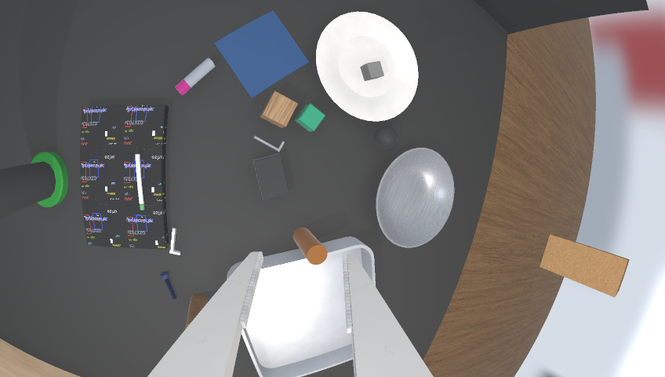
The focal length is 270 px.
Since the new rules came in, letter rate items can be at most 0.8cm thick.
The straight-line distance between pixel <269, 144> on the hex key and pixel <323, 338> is 39.7cm.
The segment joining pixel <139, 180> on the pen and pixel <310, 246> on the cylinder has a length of 26.4cm.
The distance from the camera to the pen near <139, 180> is 30.7cm.
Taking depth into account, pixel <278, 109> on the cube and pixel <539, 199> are 260.3cm apart.
